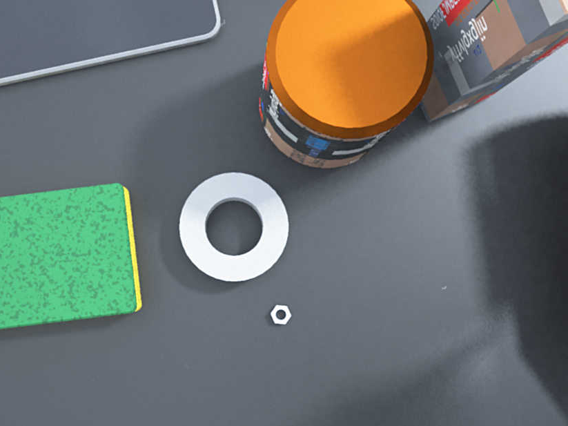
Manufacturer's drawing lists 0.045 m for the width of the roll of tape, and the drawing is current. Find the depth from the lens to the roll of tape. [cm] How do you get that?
Physical size = 4.5 cm (as stated)
Edges: (195, 264), (271, 188)
Size in the image = sqrt((271 - 195)**2 + (264 - 188)**2) = 107 px
Focal length ~ 810 px
Distance from the camera = focal length * physical size / size in the image = 810 * 4.5 / 107 = 34.1 cm
